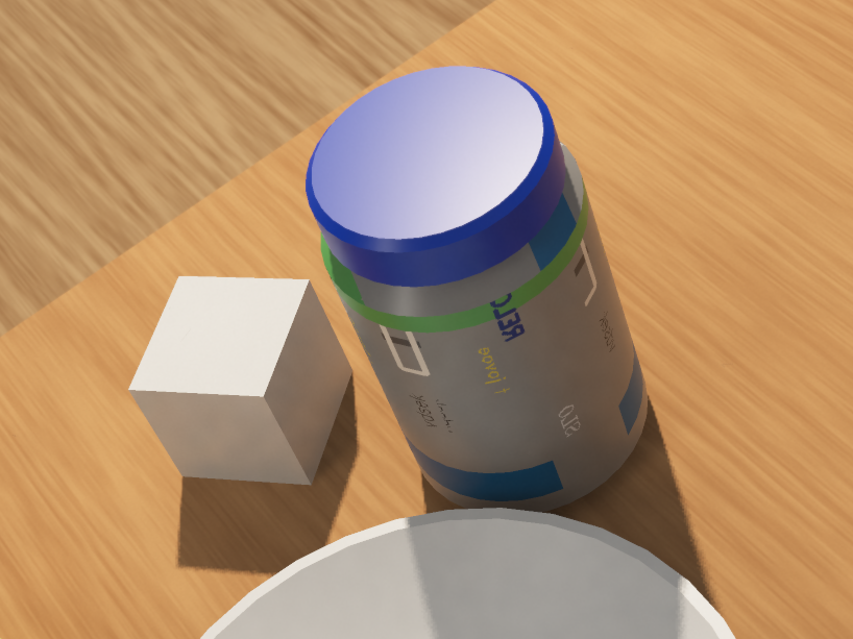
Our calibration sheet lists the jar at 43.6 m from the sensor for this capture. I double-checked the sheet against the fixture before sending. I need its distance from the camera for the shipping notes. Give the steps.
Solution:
43.6 m can't be right, so I'll go by the picture.
True size: about 5.8 cm
Edges: (357, 332), (604, 250)
Size in pixels = sqrt((604 - 357)^2 + (332 - 250)^2) = 260 px
Focal length: about 1950 px
Distance from the camera = focal length * true size / size in pixels = 1950 * 5.8 / 260 = 43.5 cm
